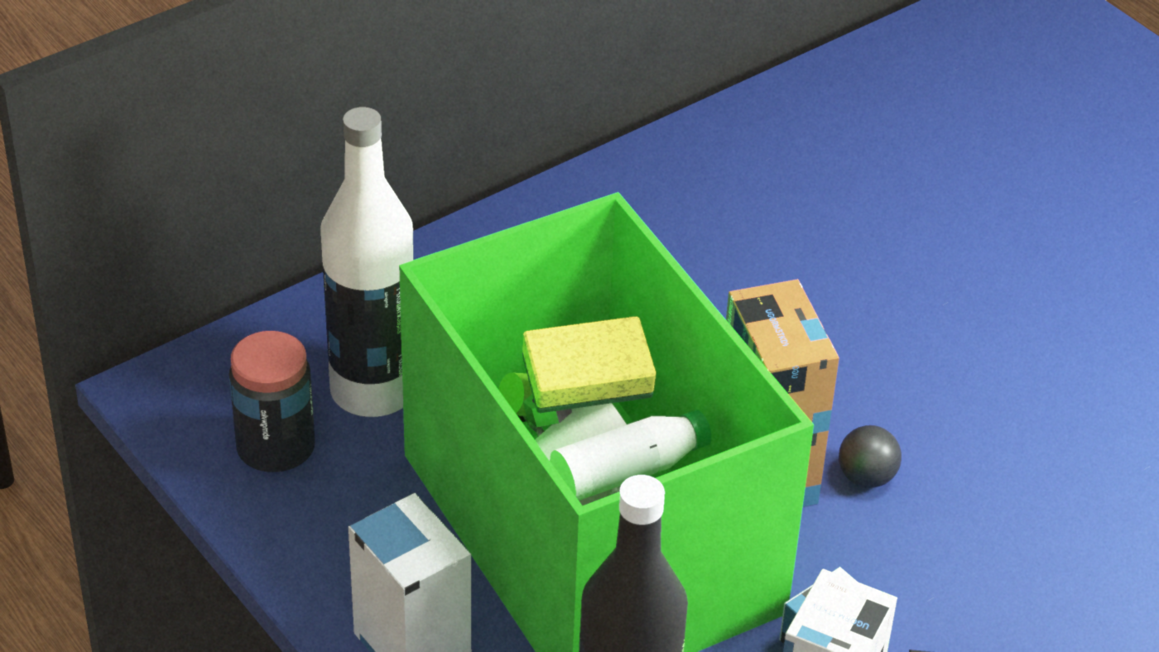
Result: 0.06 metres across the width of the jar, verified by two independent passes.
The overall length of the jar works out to 0.11 metres.
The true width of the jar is 0.06 metres.
